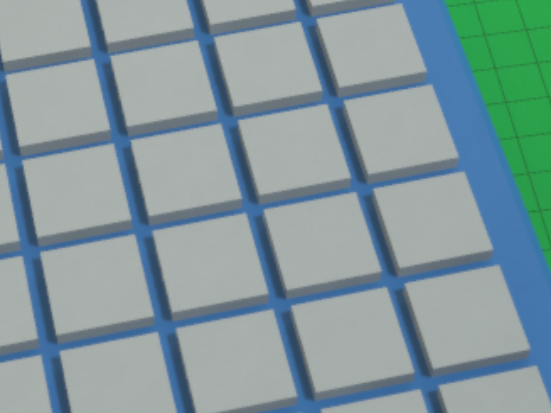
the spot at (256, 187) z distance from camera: 286mm
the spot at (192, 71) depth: 299mm
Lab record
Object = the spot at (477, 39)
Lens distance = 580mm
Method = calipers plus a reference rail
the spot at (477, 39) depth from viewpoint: 580mm
